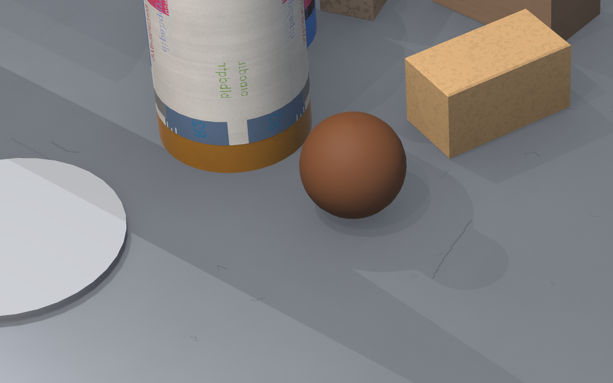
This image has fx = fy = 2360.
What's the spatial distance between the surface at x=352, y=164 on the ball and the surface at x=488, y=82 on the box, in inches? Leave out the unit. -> 3.1
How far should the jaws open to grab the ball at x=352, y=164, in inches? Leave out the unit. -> 1.7
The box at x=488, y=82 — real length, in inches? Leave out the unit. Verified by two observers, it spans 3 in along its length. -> 3
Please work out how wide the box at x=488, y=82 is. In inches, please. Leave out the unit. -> 1.8
